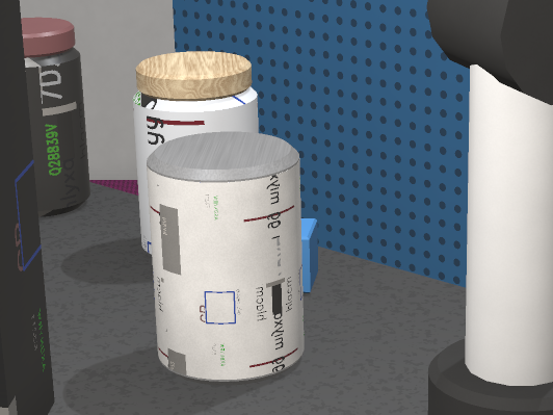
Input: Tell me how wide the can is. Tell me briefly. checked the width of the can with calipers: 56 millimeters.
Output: The can has a width of 56 millimeters.
